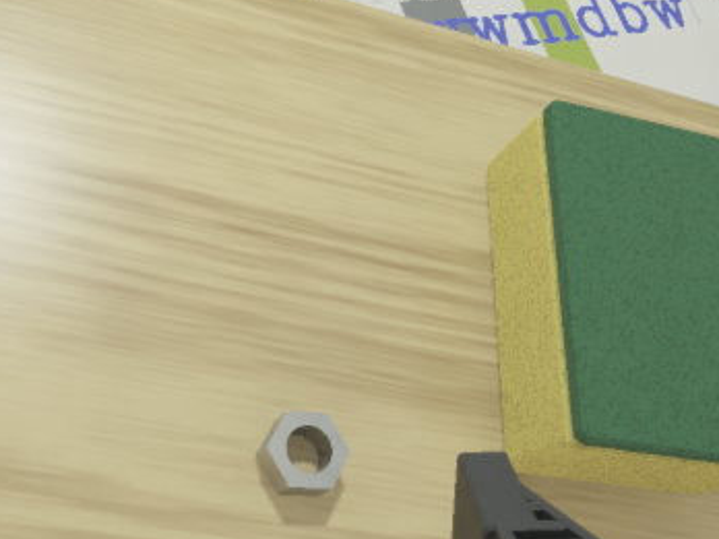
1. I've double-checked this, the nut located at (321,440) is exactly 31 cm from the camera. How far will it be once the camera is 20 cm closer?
11 cm.
